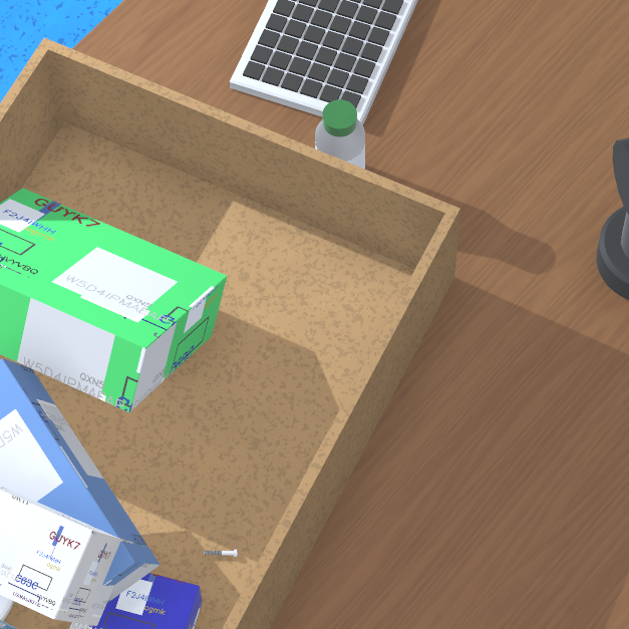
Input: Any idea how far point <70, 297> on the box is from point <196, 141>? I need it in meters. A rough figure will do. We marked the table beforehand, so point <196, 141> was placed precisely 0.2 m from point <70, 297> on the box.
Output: 0.2 m
